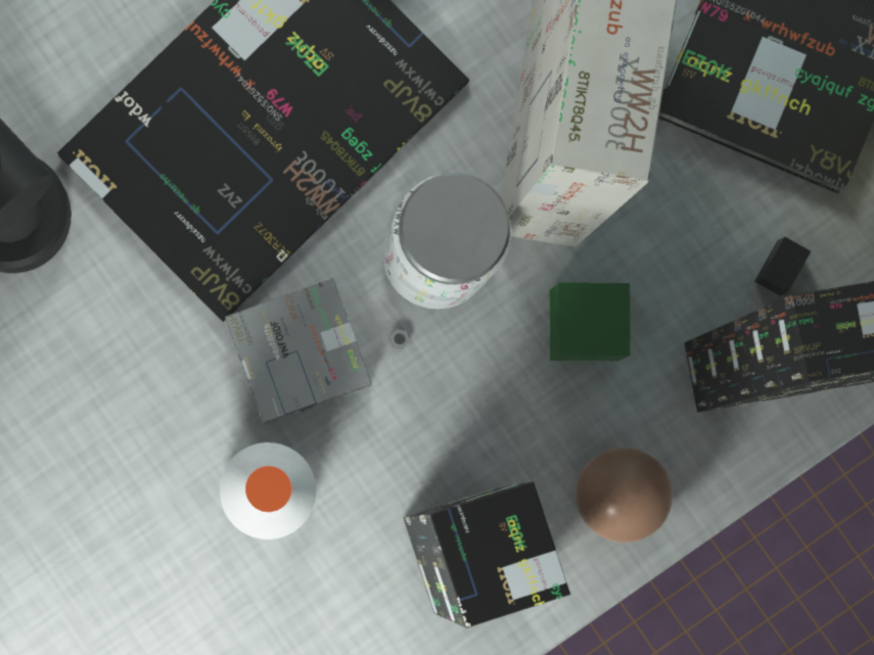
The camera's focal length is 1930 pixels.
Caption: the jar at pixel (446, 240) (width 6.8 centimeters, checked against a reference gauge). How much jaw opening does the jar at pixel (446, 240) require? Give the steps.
True size = 6.8 cm (your figure)
No estimate is needed, so the answer is 6.8 cm.
